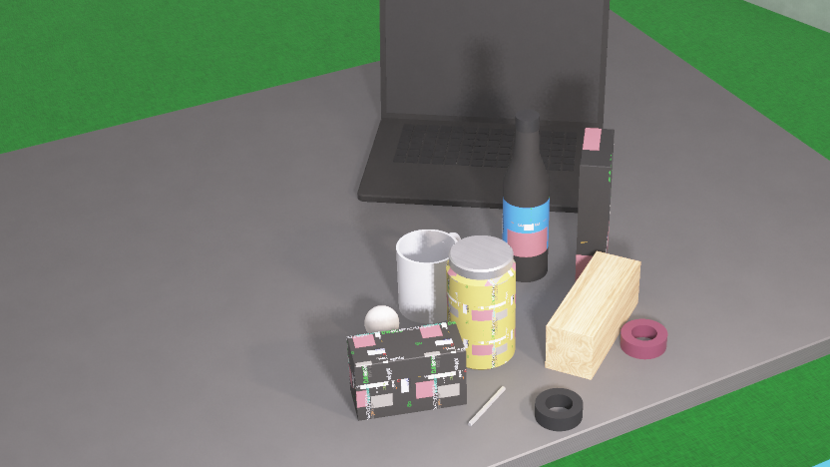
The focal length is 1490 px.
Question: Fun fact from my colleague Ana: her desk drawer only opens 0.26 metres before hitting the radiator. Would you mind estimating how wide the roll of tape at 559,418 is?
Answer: I'd say 0.05 metres.

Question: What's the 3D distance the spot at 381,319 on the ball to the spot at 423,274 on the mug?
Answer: It comes to 0.08 metres.

